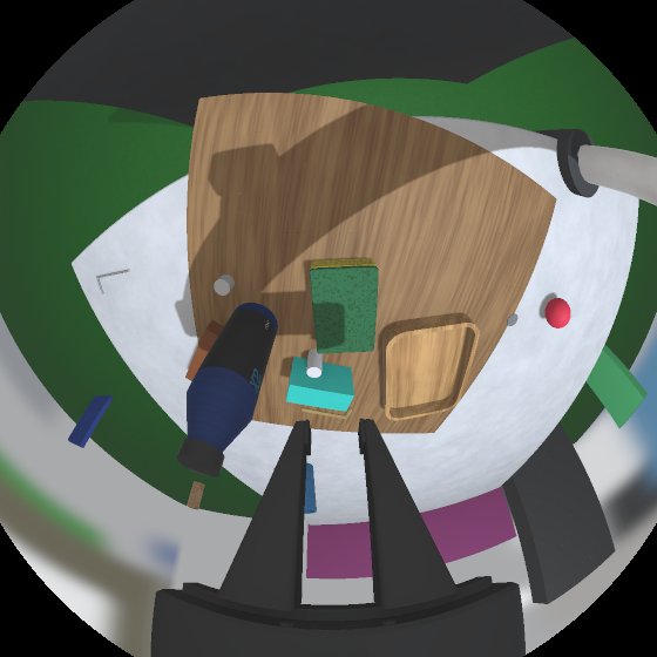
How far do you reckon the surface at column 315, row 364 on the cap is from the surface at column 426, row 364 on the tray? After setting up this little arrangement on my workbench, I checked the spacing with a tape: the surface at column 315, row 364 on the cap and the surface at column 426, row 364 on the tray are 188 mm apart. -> I get 188 mm.
